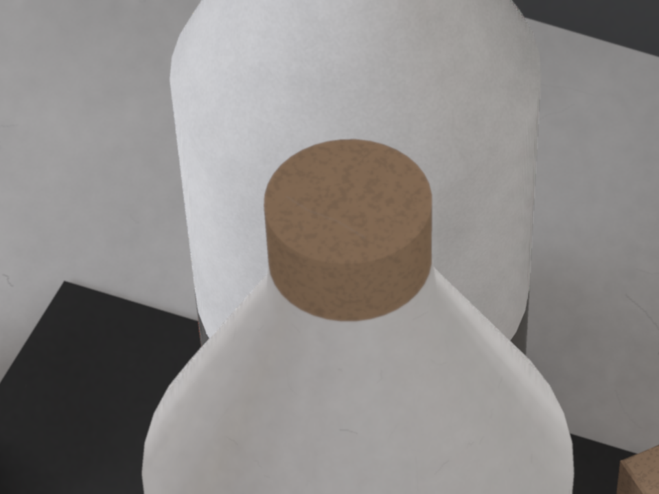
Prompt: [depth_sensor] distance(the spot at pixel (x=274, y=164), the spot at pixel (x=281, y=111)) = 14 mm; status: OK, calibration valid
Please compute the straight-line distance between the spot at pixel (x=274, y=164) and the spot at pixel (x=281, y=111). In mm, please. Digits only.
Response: 14

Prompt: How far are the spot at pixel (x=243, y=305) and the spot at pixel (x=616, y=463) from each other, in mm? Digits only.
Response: 365

